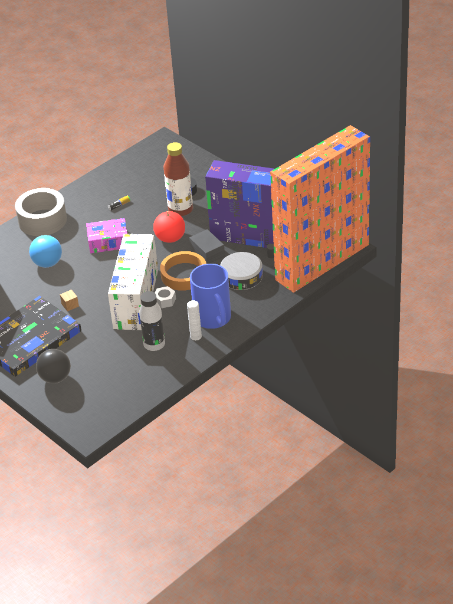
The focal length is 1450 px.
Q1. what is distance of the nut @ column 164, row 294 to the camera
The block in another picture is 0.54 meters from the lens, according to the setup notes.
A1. About 2.9 meters.

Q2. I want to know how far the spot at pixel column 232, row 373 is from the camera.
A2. About 3.78 meters.

